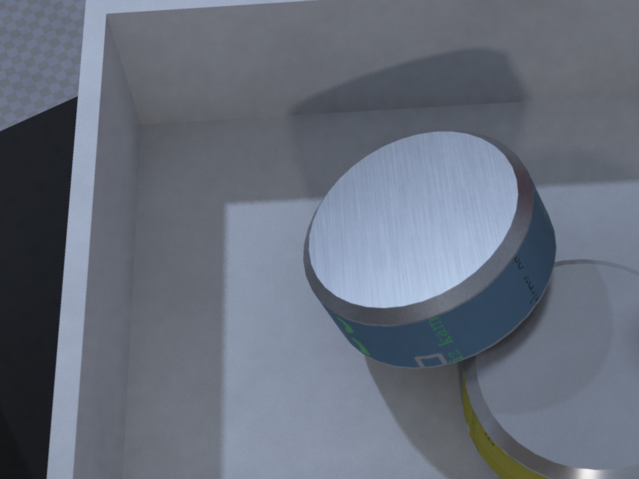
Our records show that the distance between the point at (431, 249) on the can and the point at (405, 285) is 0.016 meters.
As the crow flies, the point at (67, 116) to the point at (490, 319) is 0.223 meters.
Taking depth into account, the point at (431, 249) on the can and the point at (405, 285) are 0.016 meters apart.
